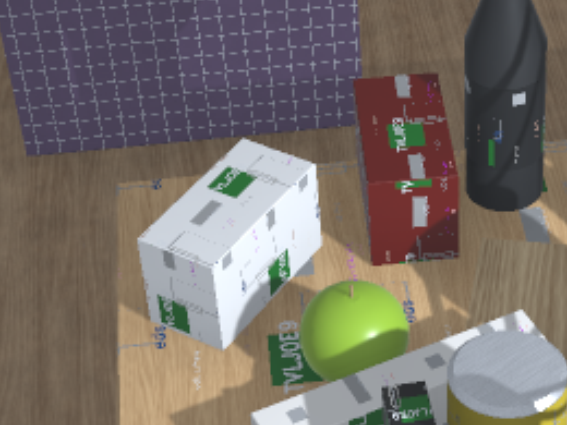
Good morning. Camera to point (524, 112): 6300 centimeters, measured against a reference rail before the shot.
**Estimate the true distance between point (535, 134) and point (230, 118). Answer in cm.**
I'd say 137.1 centimeters.

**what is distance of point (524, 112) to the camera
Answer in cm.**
I think there's been a mix-up: it looks like 130.5 centimeters, not 6300 centimeters.

